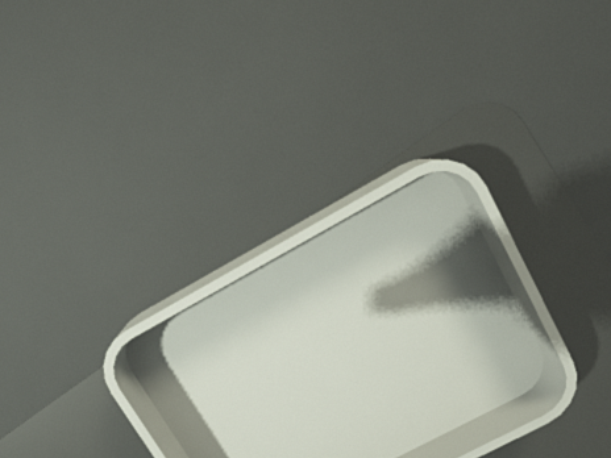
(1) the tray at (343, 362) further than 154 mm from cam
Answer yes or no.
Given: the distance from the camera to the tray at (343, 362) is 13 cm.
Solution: No.
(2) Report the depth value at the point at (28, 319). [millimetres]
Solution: 127 mm.
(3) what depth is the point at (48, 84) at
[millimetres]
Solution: 120 mm.
